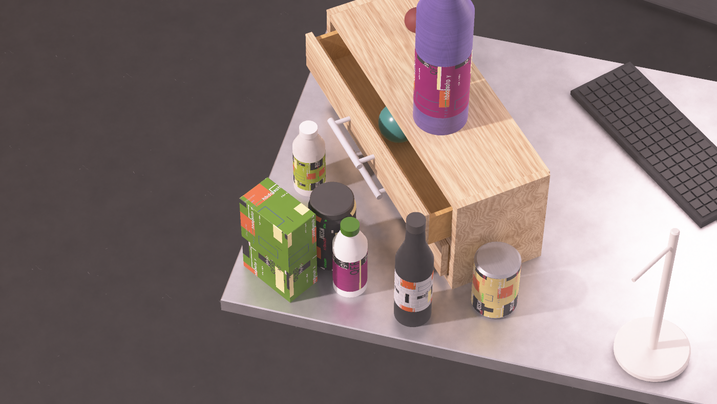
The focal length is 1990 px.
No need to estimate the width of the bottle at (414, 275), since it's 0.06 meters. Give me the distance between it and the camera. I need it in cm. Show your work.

True size ≈ 6.0 cm (as stated)
Edges: (395, 268), (433, 270)
Size in pixels = √((433 − 395)² + (270 − 268)²) = 38 px
Depth = focal length × true size / size in pixels = 1990 × 6.0 / 38 = 314.2 cm
